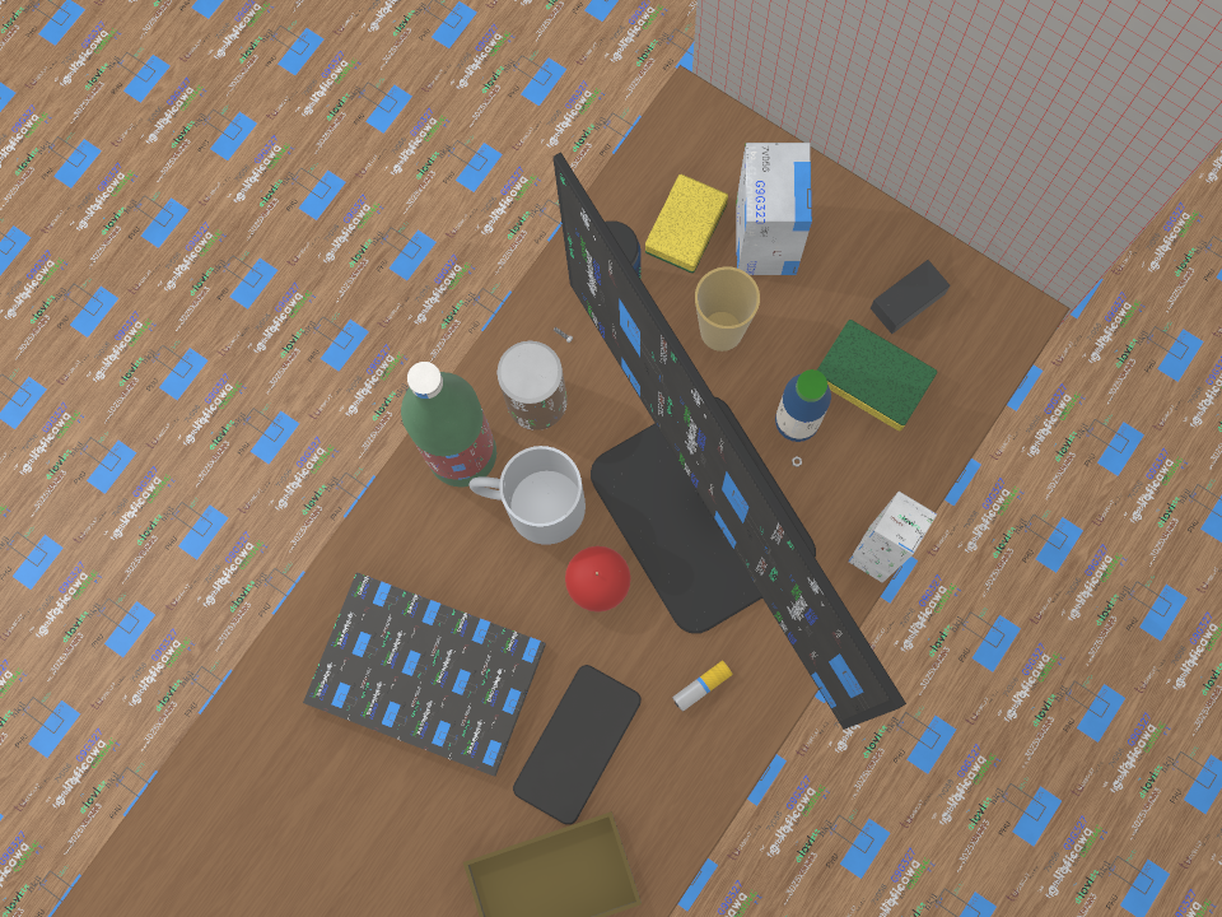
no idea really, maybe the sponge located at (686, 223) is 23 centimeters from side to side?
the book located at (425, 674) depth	161 centimeters
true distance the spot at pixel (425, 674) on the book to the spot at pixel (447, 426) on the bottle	29 centimeters
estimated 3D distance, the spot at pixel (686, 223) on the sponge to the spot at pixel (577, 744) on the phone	57 centimeters
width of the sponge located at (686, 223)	6 centimeters
